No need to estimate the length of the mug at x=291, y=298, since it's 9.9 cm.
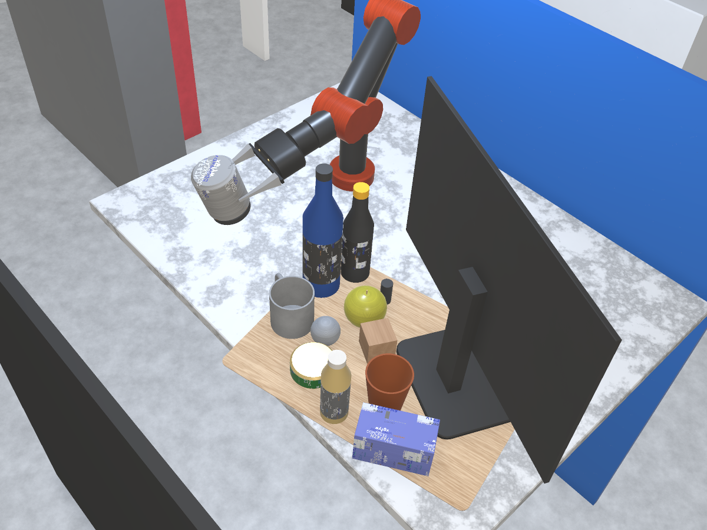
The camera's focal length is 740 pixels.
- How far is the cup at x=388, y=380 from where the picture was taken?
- It's 108.7 cm away.
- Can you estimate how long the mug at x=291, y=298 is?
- I'll go with the given 9.9 cm.
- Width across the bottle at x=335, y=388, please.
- 4 cm wide.
